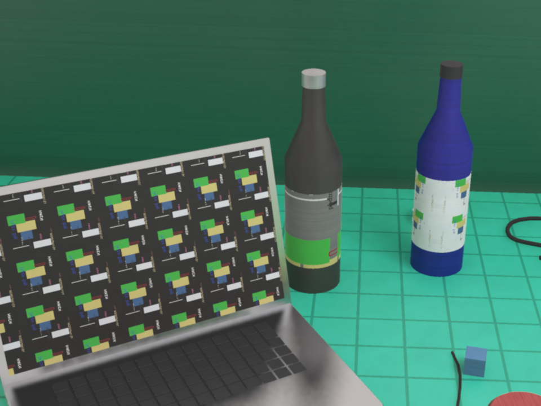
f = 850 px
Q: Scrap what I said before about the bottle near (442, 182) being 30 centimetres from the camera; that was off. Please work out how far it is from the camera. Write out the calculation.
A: Physical span: about 30.7 cm
Edge pixels: (433, 276), (453, 60)
Span in the image = sqrt((453 - 433)^2 + (276 - 60)^2) = 217 px
Depth = focal length * physical span / span in the image = 850 * 30.7 / 217 = 120.3 cm
